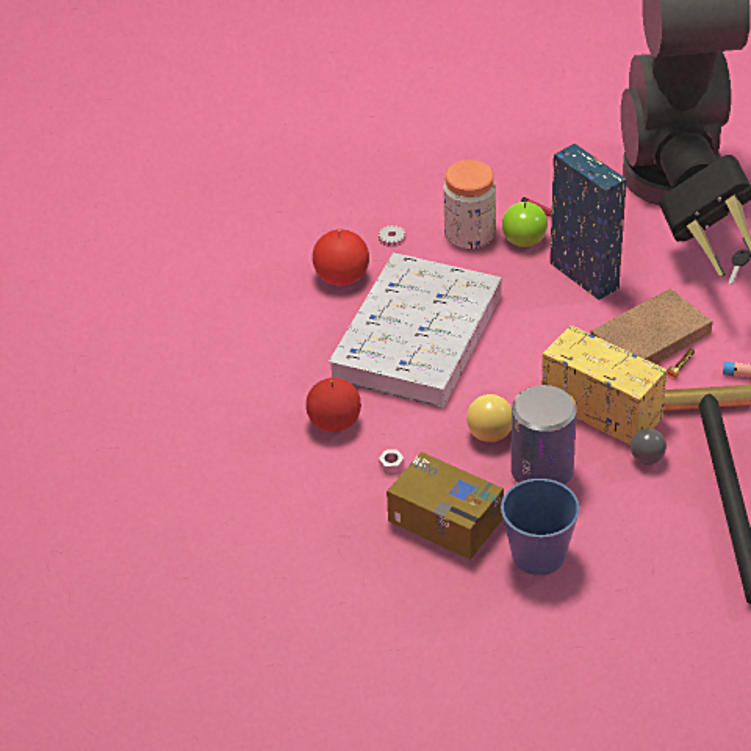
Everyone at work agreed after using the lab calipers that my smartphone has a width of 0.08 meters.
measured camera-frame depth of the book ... 2.29 meters
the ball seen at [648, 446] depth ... 2.14 meters
